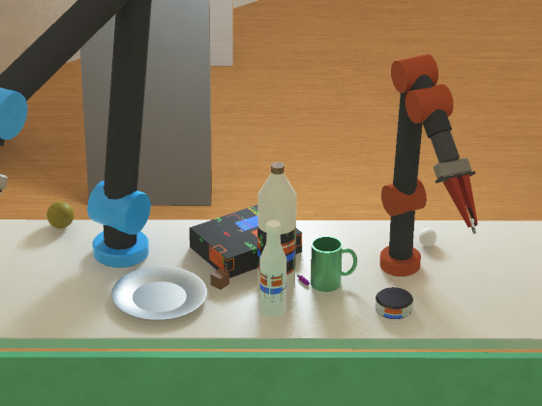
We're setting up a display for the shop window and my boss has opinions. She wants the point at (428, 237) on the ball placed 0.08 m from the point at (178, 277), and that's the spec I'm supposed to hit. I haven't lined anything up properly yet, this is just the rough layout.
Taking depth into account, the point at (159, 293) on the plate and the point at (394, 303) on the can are 0.54 m apart.
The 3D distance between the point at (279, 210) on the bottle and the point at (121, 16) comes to 0.56 m.
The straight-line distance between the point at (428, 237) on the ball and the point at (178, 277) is 0.61 m.
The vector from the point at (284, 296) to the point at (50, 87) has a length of 2.6 m.
